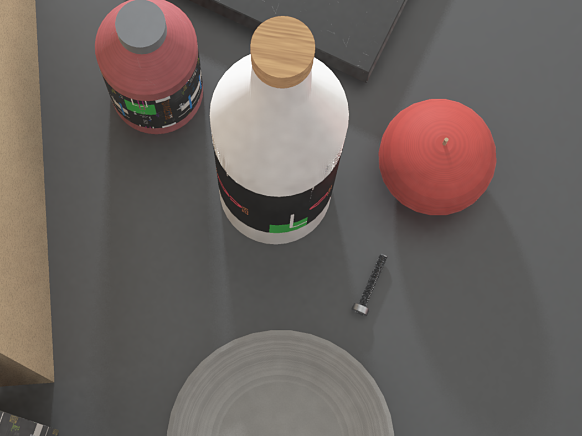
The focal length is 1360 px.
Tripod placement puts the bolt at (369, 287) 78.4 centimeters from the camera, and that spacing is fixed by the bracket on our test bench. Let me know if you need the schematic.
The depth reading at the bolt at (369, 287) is 78.4 centimeters.
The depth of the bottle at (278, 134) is 60.8 centimeters.
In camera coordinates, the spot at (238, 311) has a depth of 78.7 centimeters.
